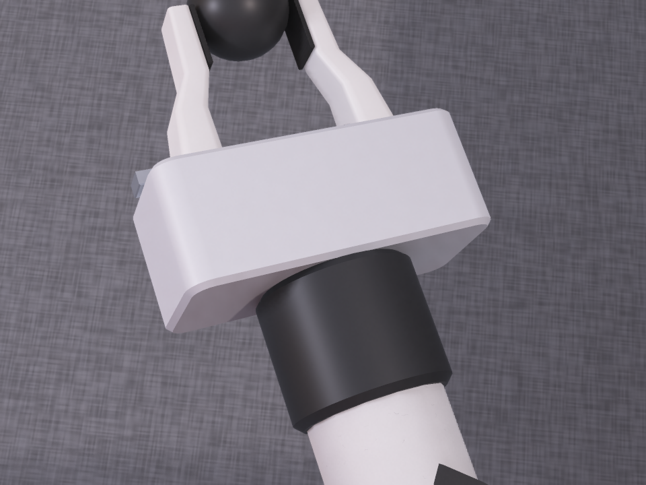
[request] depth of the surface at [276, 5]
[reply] The surface at [276, 5] sits about 44 centimetres away.
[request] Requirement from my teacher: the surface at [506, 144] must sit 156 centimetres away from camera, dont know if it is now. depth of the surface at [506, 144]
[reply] It's about 142 centimetres away.
